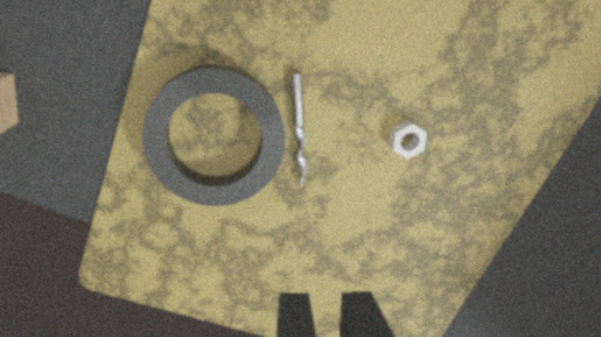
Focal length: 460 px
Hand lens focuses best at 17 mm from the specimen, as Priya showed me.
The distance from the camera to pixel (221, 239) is 418 mm.
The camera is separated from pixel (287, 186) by 410 mm.
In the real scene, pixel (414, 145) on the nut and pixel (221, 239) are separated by 188 mm, point to point.
